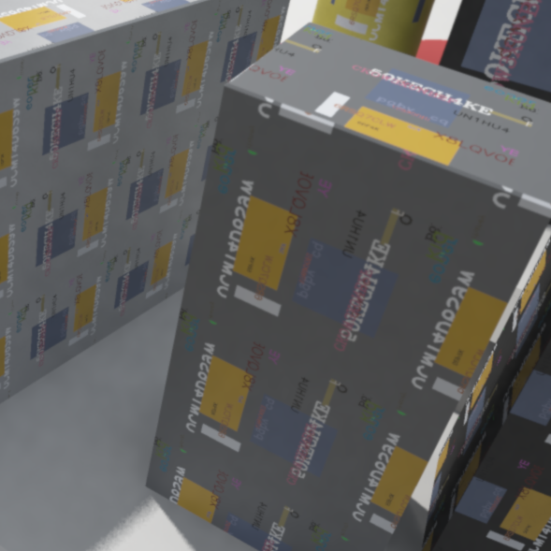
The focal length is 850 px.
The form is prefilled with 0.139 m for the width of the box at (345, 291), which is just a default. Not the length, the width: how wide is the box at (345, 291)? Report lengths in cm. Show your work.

Distance from the camera ≈ 25.3 cm
Endpoints: (197, 223), (477, 363)
Apparent size = sqrt((477 - 197)^2 + (363 - 223)^2) = 313 px
Real size = distance from the camera * apparent size / focal length = 25.3 * 313 / 850 = 9.3 cm
